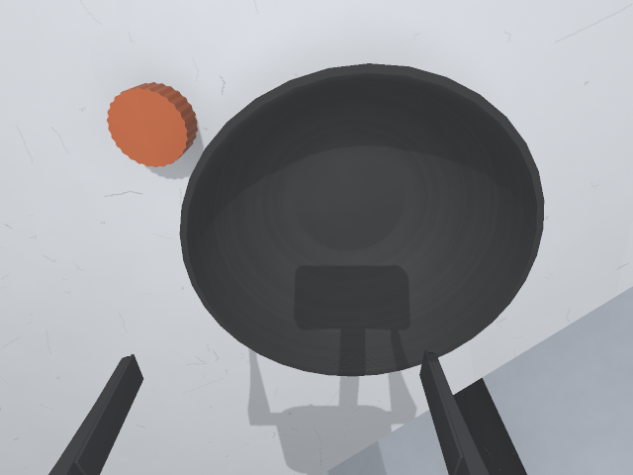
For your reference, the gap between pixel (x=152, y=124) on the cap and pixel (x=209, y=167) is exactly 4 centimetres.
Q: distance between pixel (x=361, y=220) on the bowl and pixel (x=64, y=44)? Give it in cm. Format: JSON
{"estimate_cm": 14.6}

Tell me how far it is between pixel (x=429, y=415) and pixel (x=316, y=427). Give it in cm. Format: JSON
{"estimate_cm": 24.4}

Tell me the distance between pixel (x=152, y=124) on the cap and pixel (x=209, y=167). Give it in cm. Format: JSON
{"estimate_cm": 4}

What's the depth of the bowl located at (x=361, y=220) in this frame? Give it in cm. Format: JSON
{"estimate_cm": 18.4}

